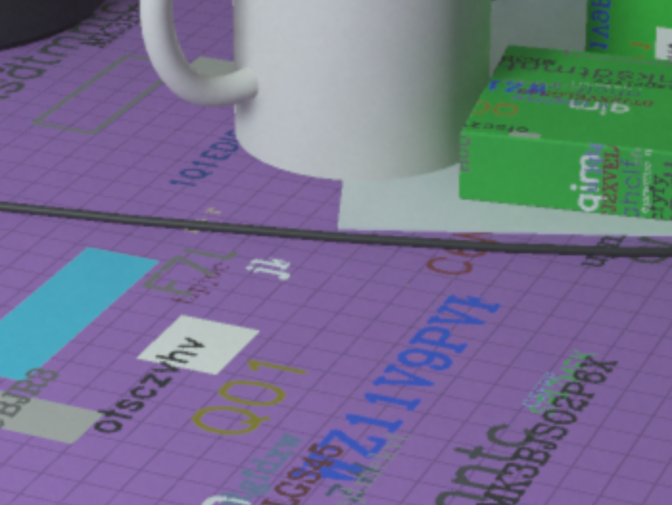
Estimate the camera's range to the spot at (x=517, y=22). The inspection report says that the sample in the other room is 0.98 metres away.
0.973 metres
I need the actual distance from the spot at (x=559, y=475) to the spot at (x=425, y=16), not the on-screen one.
0.194 metres
